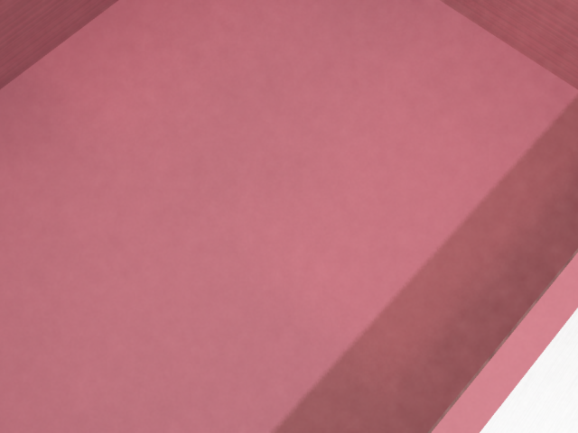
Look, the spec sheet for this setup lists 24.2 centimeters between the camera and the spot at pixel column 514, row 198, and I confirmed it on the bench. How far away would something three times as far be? 72.6 centimeters.
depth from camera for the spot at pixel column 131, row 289 22.4 centimeters.
